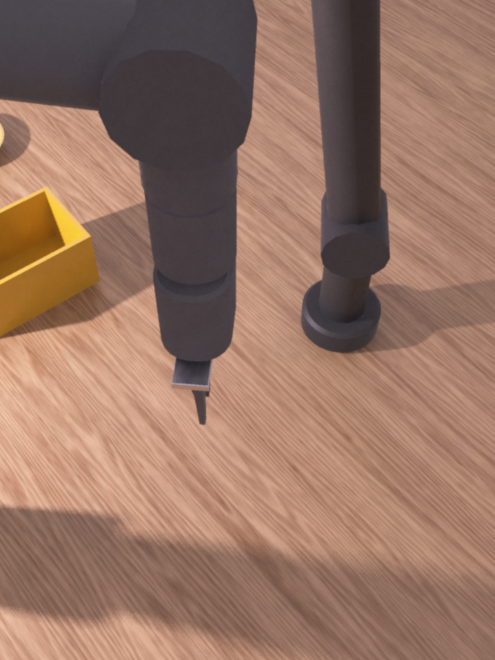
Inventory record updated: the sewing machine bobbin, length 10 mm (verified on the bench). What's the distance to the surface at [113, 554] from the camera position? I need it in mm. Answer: roughly 802 mm
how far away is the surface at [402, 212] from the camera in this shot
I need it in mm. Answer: roughly 1074 mm
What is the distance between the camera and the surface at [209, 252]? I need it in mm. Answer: roughly 430 mm
